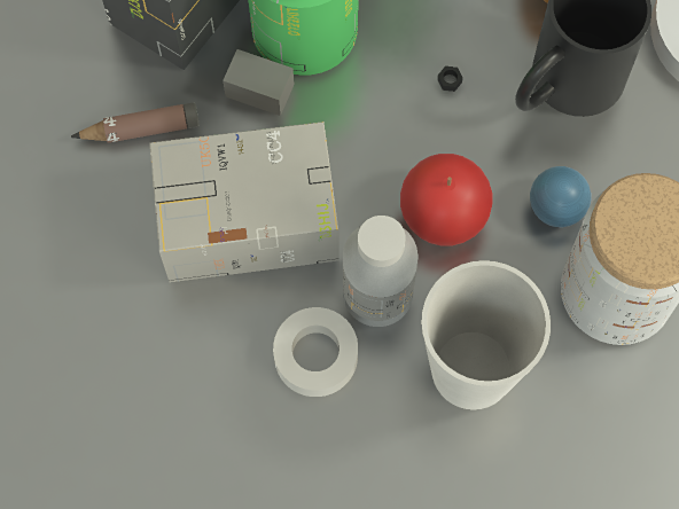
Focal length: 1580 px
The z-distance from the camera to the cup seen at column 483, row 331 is 1.08 meters.
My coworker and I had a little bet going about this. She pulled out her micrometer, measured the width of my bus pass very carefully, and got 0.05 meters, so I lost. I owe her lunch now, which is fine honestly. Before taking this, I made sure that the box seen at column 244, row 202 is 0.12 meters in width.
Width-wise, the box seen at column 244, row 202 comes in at 0.12 meters.
